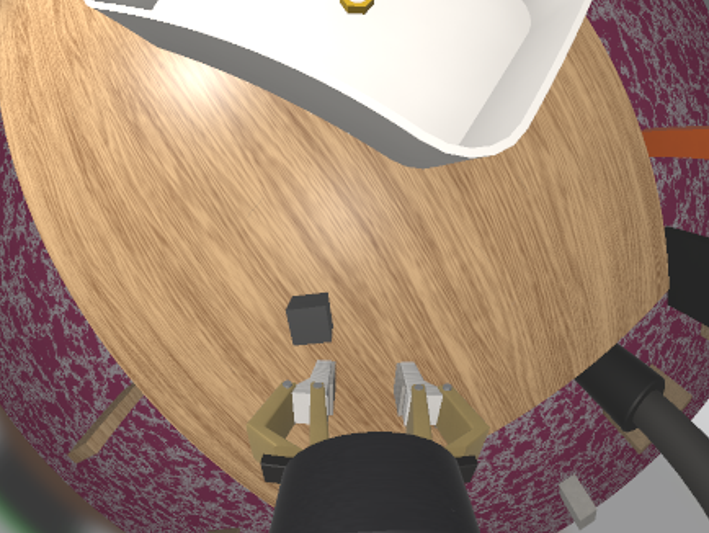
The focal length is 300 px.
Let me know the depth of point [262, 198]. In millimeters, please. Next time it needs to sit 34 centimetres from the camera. 180 mm
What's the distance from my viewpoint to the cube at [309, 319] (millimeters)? 175 mm
